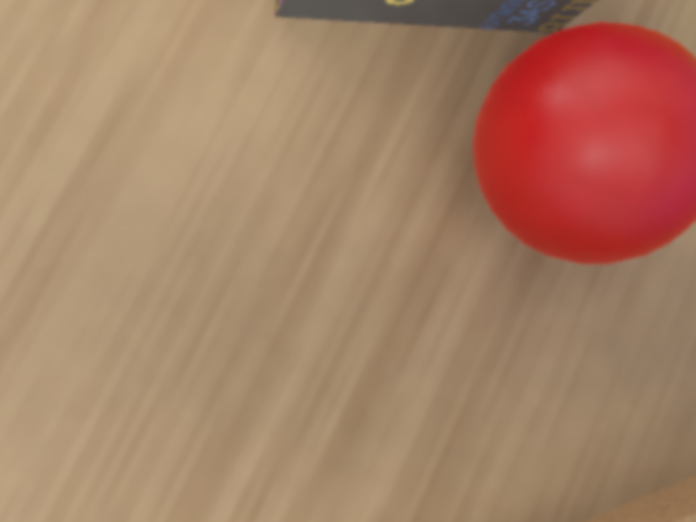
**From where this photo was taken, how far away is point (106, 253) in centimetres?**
19

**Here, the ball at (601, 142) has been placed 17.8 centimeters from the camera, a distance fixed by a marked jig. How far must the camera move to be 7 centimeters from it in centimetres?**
10.8

